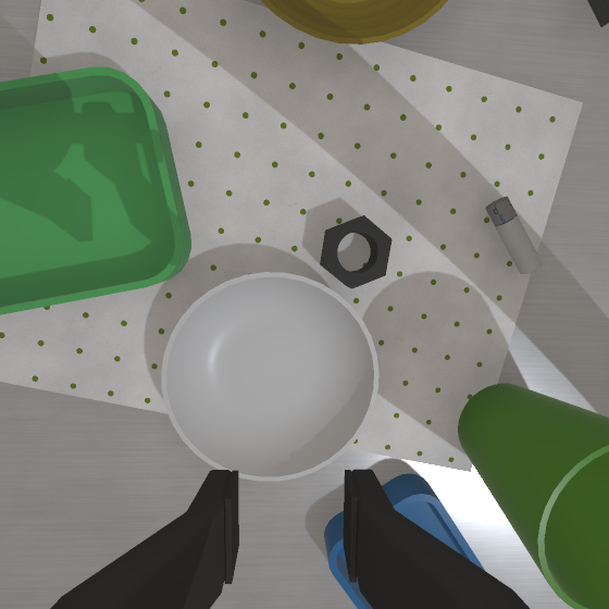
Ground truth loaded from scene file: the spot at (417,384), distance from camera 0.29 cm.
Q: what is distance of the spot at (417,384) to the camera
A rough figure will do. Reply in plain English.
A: About 0.29 meters, going by the photo. Is 0.29 cm a typo?
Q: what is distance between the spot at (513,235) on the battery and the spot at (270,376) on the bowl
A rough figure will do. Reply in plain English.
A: Close to 0.18 meters.
